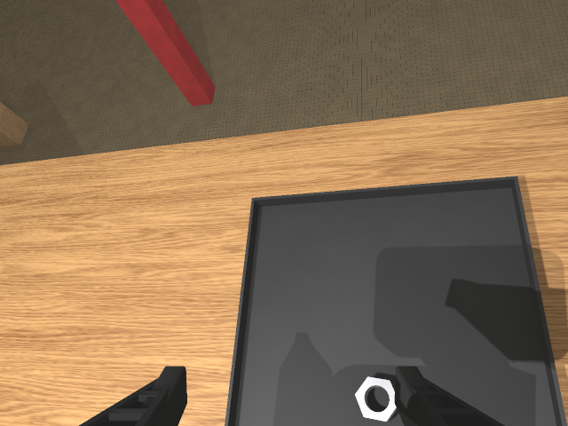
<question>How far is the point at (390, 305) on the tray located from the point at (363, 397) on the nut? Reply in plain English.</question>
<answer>The direct distance between the point at (390, 305) on the tray and the point at (363, 397) on the nut works out to 0.07 metres.</answer>
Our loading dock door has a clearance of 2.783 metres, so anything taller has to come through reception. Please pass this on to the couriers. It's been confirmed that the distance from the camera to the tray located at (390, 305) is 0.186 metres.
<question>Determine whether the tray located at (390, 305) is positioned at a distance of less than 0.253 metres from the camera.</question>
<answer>yes</answer>
